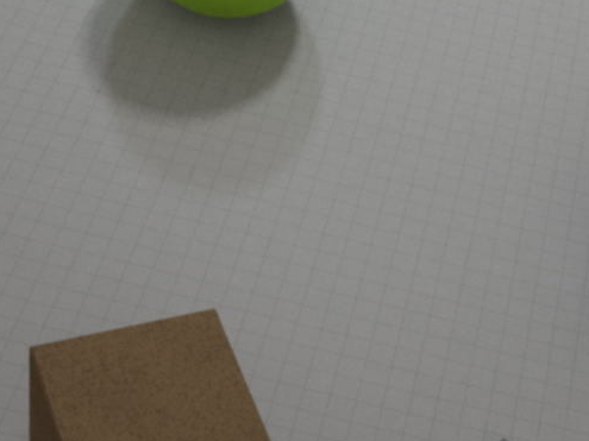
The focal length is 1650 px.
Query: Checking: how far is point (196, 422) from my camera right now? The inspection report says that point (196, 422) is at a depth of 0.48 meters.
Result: 0.48 meters
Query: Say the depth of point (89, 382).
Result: 0.486 meters
